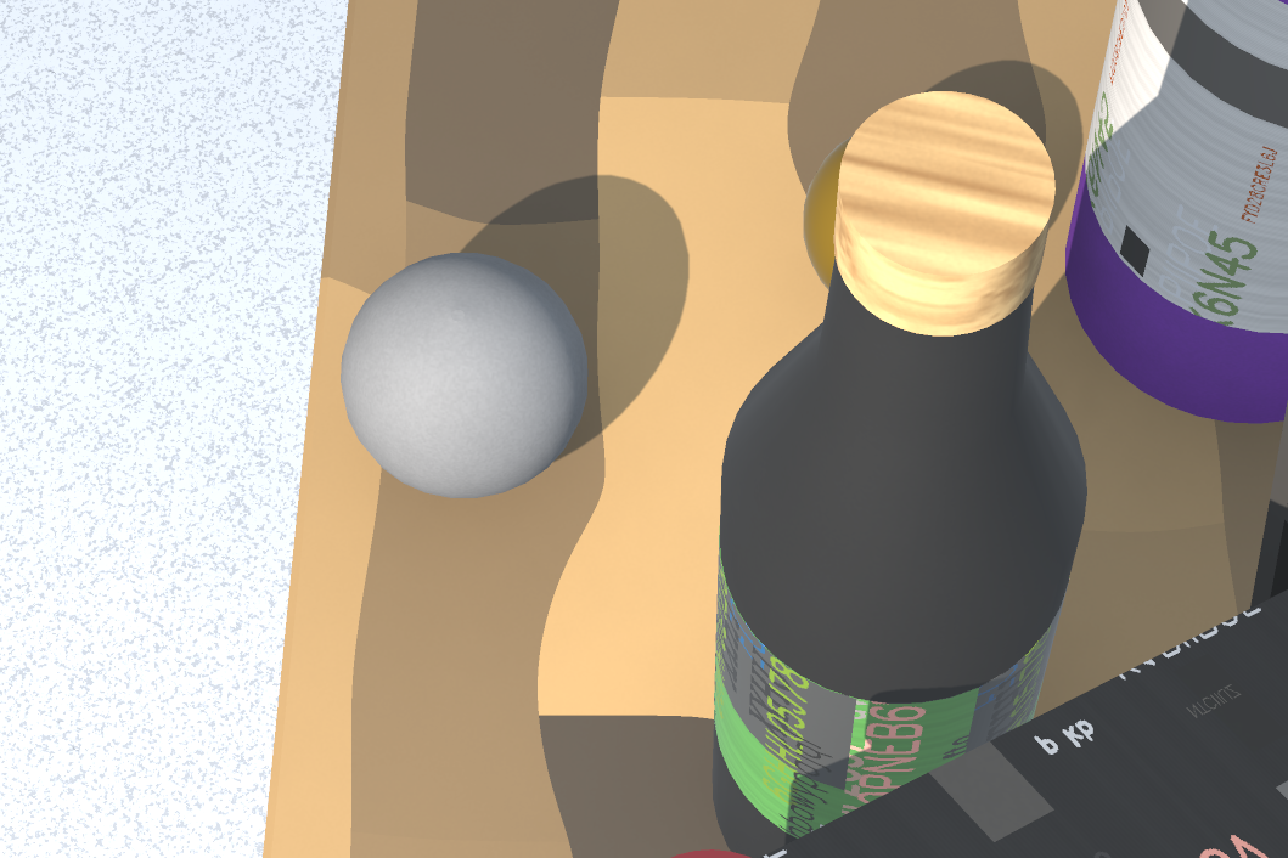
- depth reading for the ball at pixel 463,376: 64.4 cm
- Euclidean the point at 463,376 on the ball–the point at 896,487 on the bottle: 16.8 cm
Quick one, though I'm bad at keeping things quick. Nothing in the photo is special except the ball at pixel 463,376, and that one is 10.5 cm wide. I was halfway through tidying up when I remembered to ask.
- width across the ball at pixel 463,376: 10.5 cm
